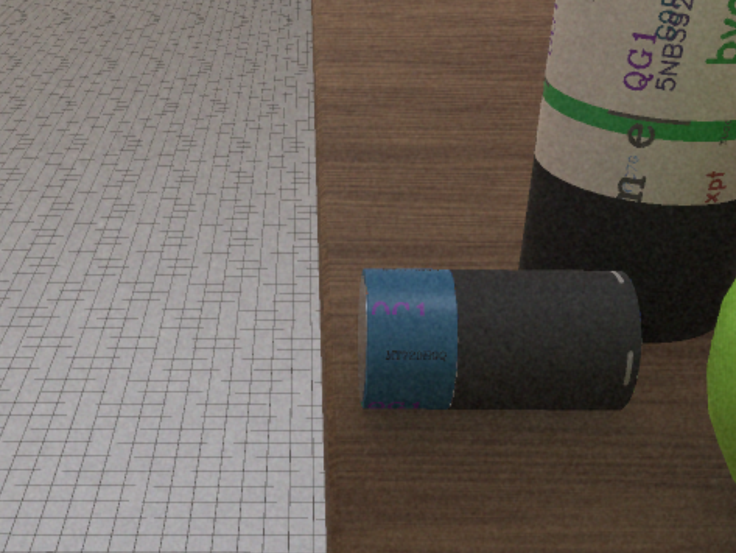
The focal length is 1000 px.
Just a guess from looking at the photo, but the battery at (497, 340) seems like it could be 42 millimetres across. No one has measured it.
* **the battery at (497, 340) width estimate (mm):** 32
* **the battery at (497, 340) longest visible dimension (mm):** 62
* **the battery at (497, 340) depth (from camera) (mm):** 220
